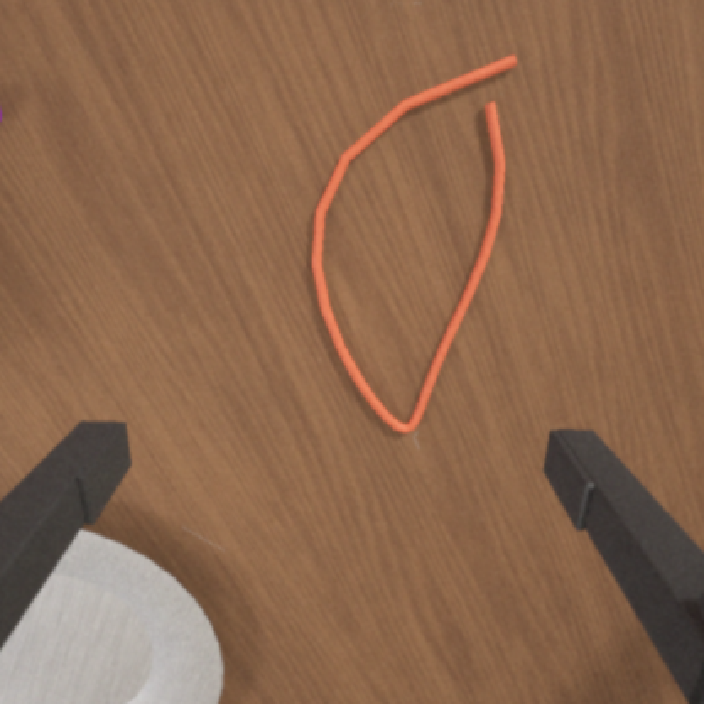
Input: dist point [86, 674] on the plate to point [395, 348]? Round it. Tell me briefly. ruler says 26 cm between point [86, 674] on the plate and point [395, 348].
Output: The Euclidean distance from point [86, 674] on the plate to point [395, 348] measures 26 cm.
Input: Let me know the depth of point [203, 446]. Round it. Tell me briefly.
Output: Point [203, 446] is at a depth of 28 cm.
